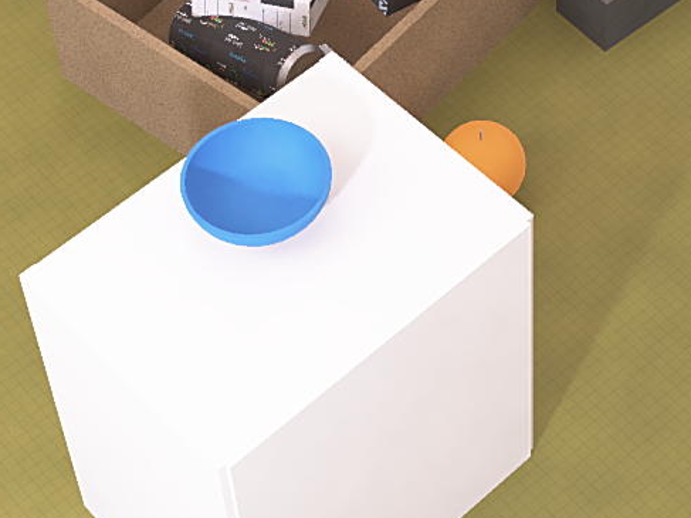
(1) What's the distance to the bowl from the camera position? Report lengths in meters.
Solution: 1.44 m
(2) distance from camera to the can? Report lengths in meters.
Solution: 1.76 m
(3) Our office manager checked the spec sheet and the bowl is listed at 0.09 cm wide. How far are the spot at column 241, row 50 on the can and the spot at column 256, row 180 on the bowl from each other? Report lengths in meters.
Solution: 0.33 m
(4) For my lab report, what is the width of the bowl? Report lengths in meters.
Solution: I think there's been a mix-up: it looks like 0.09 m, not 0.09 cm.
